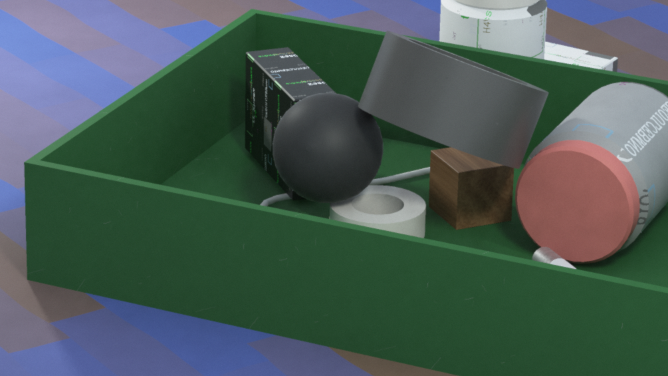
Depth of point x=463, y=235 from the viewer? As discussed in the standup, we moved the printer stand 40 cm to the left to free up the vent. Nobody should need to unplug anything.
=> About 166 cm.
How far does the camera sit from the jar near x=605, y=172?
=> About 158 cm.
